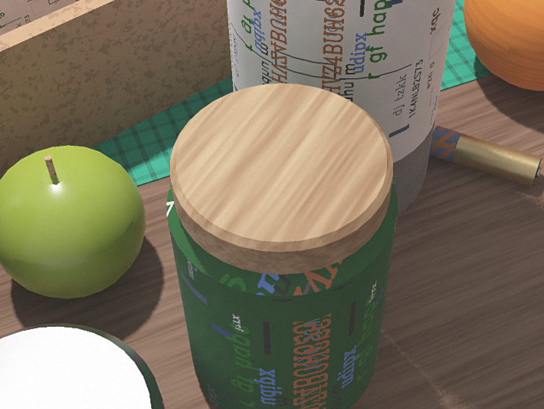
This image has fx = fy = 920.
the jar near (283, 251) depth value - 25.5 centimetres
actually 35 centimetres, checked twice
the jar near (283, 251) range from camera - 35 centimetres
